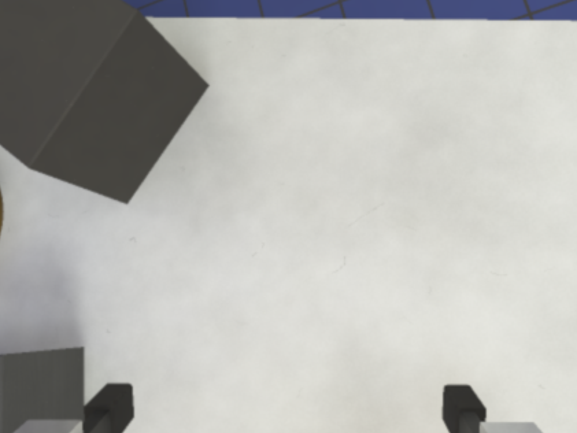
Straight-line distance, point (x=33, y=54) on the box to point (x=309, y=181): 0.13 m.
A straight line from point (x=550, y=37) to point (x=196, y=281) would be 0.21 m long.
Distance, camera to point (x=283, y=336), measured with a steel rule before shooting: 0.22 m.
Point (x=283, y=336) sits 0.22 m from the camera.
